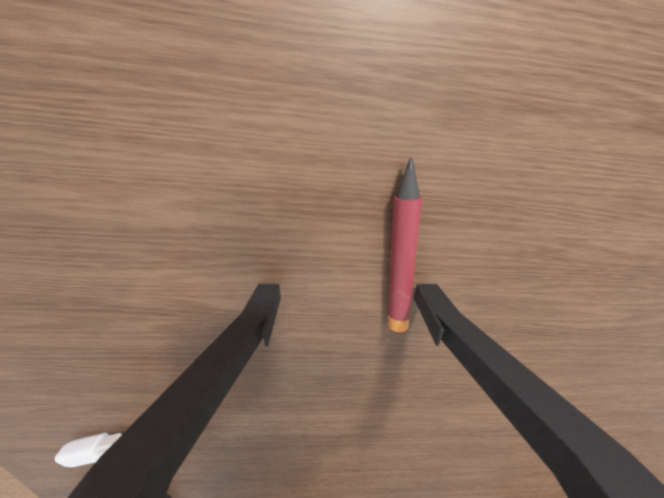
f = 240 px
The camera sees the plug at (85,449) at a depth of 16.9 cm.
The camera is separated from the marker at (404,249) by 10.7 cm.
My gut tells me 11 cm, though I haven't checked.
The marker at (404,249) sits 10.7 cm from the camera.
